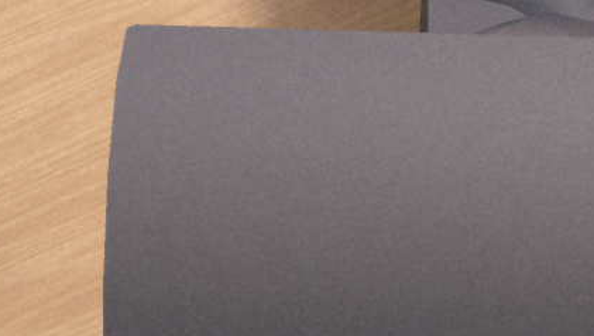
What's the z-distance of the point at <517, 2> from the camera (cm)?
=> 60.7 centimetres
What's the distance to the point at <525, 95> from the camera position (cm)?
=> 32.4 centimetres
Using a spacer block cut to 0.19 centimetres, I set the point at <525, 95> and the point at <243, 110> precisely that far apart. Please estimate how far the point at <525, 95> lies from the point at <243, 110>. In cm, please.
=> I think there's been a mix-up: it looks like 4.2 centimetres, not 0.19 centimetres.
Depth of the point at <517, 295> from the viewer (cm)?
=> 31.3 centimetres
